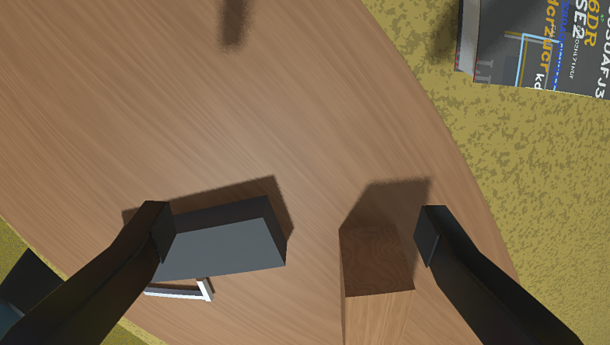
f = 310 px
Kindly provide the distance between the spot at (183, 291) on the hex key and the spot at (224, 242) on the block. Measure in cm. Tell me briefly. Close to 9 cm.
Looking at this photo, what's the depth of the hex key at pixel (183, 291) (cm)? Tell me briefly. 22 cm or so.
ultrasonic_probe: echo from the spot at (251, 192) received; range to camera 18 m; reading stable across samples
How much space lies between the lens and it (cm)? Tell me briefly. Roughly 18 cm. The 18 m figure must have the wrong number or unit.
